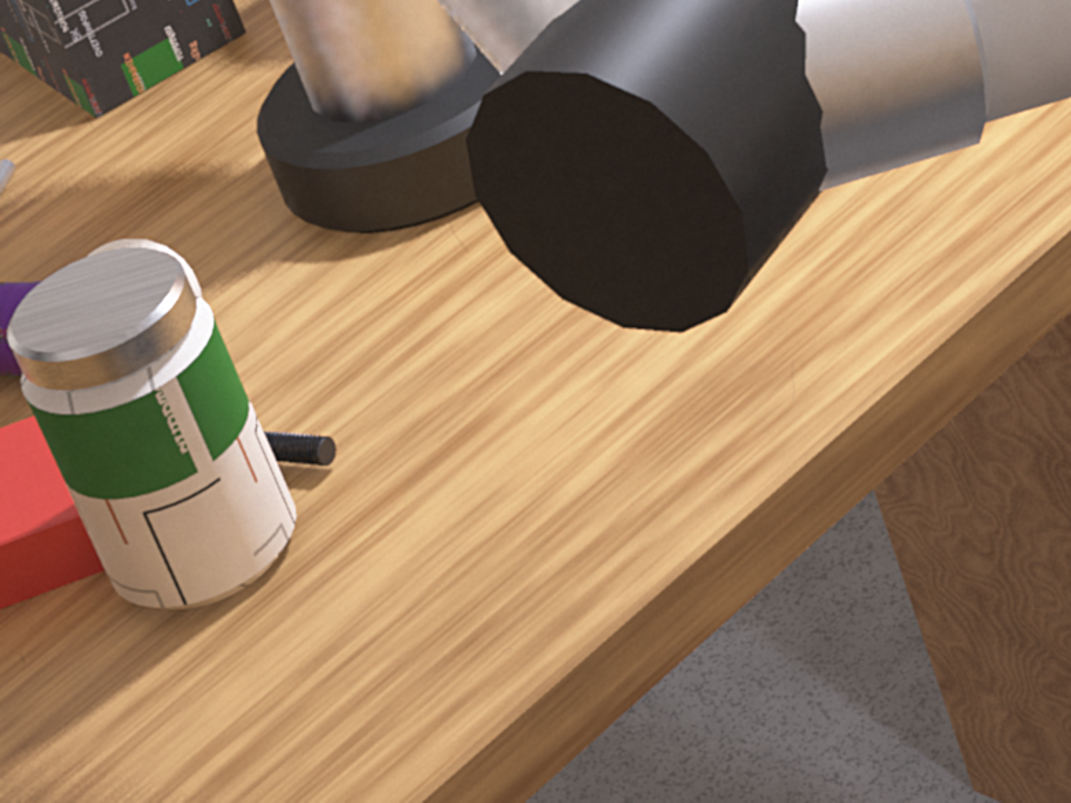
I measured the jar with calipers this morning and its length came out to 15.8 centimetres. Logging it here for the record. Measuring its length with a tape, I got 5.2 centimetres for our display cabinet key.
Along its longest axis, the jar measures 15.8 centimetres.
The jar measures 8.5 centimetres across.
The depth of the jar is 162.9 centimetres.
